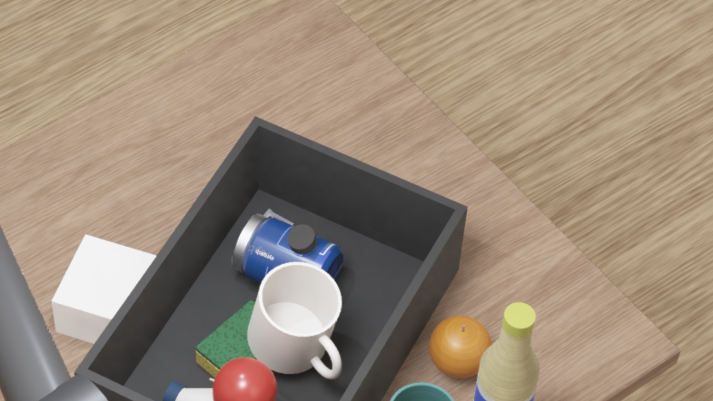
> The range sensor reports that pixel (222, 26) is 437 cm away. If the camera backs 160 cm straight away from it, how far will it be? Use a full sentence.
That comes to 597 cm.
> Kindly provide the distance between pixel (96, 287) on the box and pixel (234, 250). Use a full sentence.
The vector from pixel (96, 287) on the box to pixel (234, 250) has a length of 19 cm.
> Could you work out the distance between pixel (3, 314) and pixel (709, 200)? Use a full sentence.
The distance from pixel (3, 314) to pixel (709, 200) is 231 cm.
